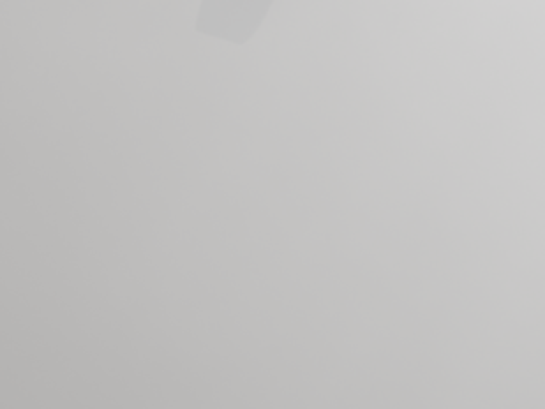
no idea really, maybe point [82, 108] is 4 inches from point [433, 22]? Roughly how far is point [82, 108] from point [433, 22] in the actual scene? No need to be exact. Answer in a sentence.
The distance is about 3 inches.

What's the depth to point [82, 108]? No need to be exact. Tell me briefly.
Around 12 inches.

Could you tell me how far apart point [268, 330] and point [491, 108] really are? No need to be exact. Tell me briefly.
About 3 inches, straight-line.

